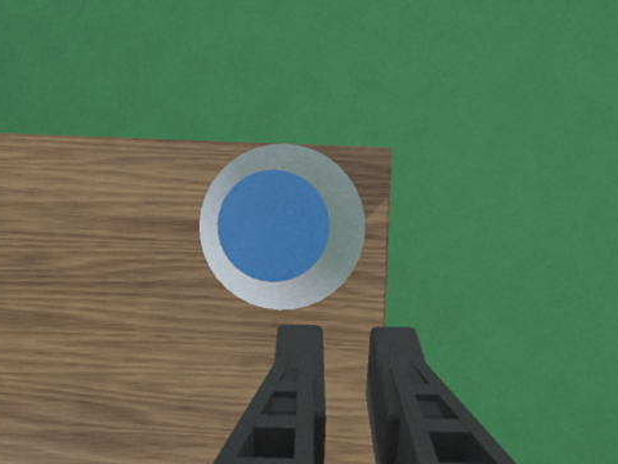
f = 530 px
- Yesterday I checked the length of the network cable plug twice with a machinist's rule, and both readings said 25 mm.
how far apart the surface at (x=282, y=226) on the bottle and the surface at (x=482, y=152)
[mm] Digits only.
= 1016
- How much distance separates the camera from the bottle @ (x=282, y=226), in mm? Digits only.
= 140
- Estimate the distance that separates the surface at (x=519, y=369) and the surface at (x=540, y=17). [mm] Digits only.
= 712
